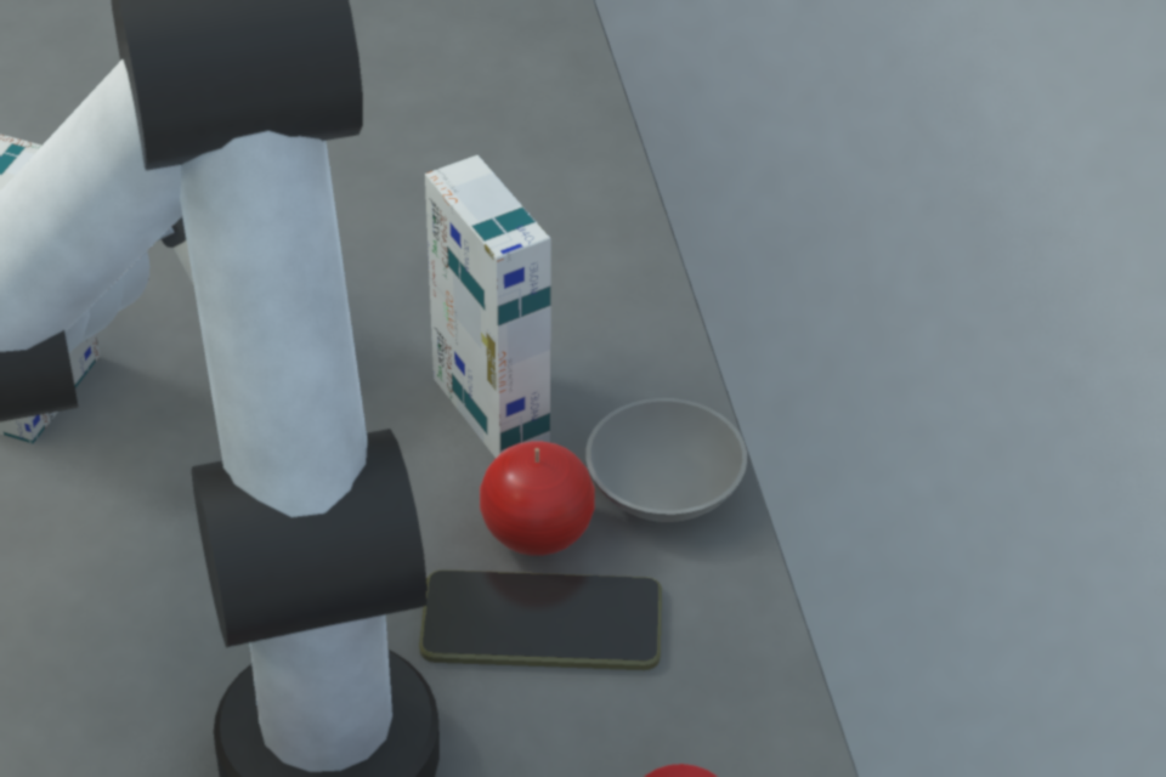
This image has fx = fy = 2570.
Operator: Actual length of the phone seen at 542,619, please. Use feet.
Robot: 0.5 ft.
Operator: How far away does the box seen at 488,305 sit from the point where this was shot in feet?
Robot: 5.2 ft.
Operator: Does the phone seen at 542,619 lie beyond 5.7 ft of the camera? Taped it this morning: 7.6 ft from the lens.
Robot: Yes.
